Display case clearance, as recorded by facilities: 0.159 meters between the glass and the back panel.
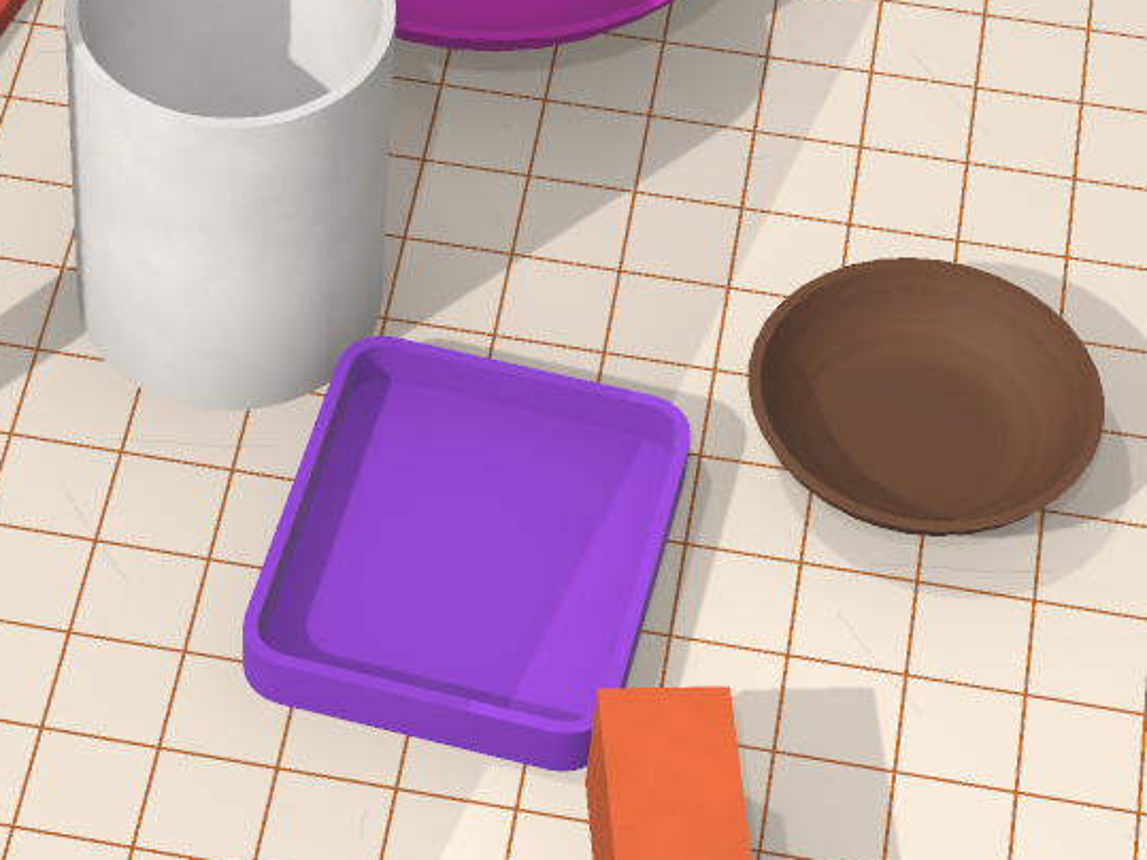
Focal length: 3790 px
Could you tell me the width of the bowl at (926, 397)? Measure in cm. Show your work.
Depth ≈ 90.4 cm
Opposite edges: (750, 397), (1103, 397)
Apparent span = 1103 - 750 = 353 px
Real span = depth · apparent span / focal length = 90.4 · 353 / 3790 = 8.4 cm
